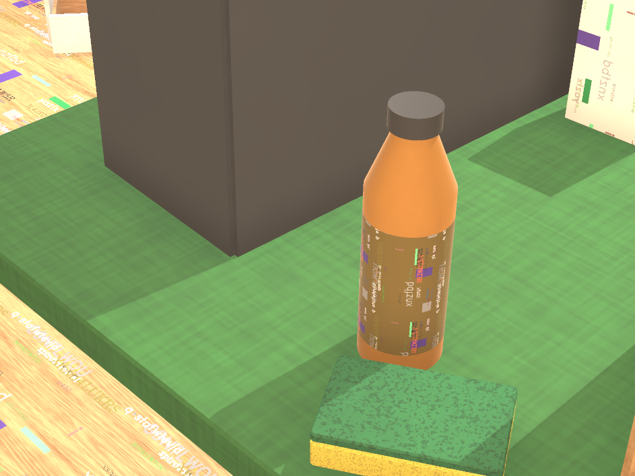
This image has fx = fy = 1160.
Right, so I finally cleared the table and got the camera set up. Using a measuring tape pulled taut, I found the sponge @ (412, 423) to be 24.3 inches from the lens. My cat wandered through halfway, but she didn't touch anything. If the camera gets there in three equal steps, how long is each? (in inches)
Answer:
8.1 inches
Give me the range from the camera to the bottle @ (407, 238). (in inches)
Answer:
24.7 inches
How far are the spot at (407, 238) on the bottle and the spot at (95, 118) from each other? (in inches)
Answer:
15.4 inches
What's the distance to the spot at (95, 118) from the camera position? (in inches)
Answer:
36.6 inches
